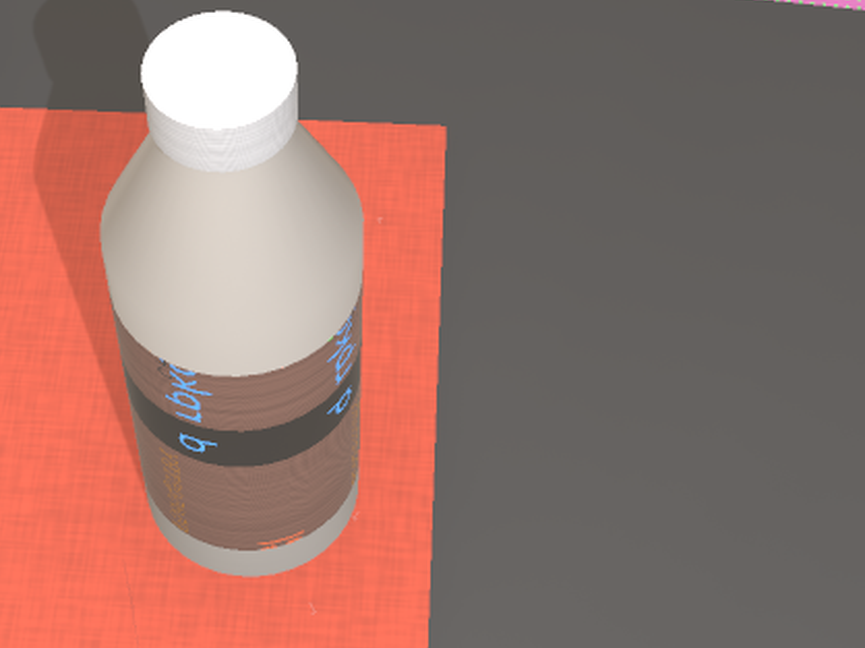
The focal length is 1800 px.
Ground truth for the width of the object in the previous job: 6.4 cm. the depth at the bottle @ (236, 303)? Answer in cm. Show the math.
Actual span ≈ 5.4 cm
Edges: (110, 293), (361, 293)
Span in pixels = 361 - 110 = 251 px
Depth = focal length * actual span / span in pixels = 1800 * 5.4 / 251 = 38.7 cm
